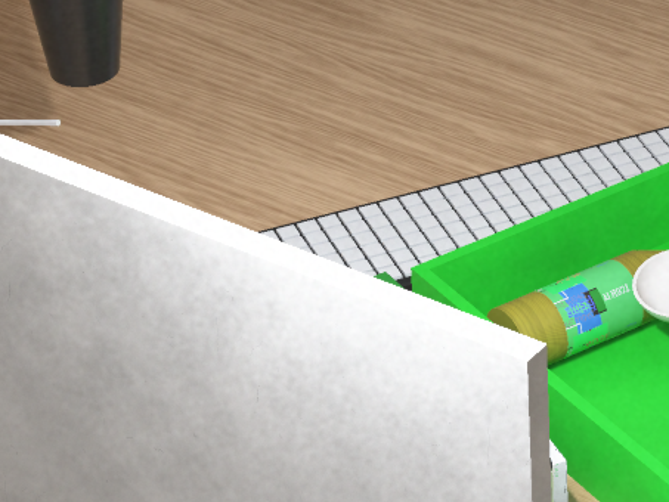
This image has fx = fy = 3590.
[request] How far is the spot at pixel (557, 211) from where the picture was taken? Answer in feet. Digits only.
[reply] 9.8
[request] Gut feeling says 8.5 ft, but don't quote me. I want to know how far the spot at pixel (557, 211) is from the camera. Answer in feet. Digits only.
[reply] 9.8
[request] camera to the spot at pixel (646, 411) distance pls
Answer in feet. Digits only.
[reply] 9.4
